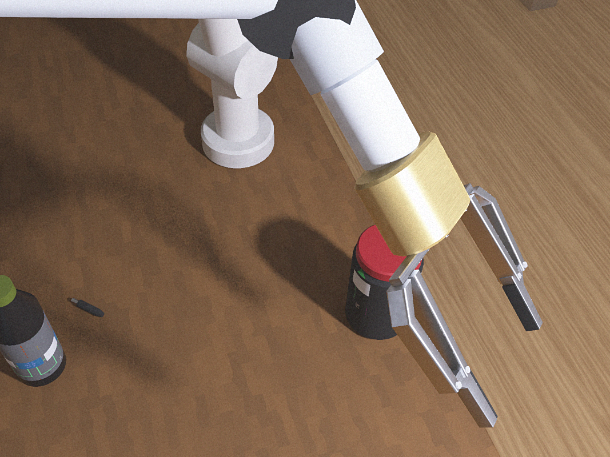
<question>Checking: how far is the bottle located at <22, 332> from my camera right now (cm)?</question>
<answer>68.8cm</answer>
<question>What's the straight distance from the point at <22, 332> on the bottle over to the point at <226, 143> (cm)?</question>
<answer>40.7cm</answer>
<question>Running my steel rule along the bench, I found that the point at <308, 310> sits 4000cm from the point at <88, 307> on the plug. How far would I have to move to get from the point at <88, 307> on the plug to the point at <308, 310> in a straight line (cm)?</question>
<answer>Roughly 26.9cm. The 4000cm figure must have the wrong number or unit.</answer>
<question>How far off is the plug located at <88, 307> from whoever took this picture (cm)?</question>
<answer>82.8cm</answer>
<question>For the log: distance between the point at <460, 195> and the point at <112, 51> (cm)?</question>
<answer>86.6cm</answer>
